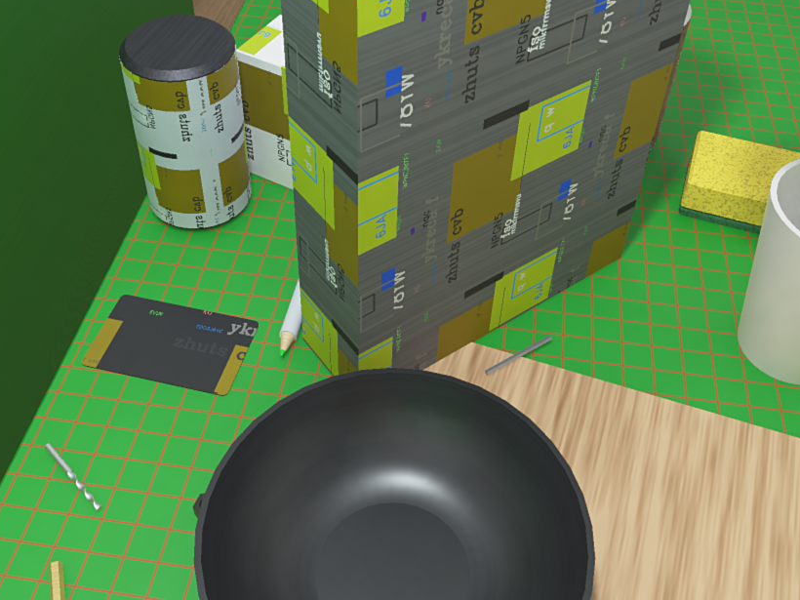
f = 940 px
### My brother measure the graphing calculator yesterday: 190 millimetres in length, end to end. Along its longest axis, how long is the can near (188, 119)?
132 millimetres.

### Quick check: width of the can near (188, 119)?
64 millimetres.

